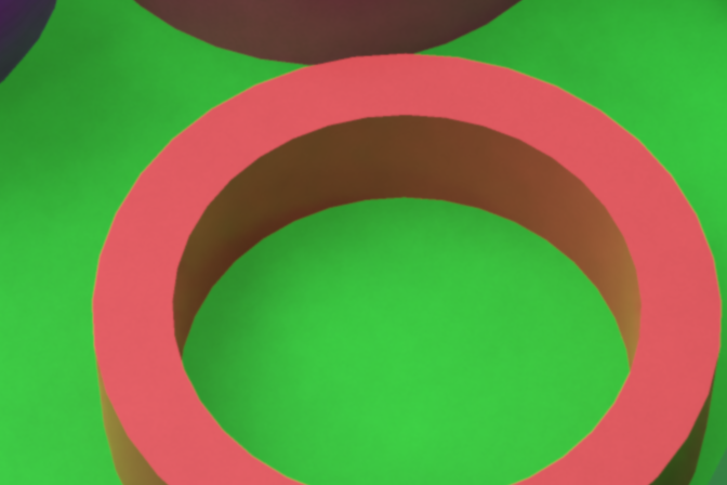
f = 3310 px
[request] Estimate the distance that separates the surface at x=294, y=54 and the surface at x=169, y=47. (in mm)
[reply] Just about 23 millimeters.
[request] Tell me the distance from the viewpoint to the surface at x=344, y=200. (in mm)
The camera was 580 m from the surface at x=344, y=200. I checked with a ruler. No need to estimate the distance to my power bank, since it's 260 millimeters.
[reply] 580 m can't be right. It looks like about 576 millimeters.
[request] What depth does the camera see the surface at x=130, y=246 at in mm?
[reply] Depth: 543 millimeters.
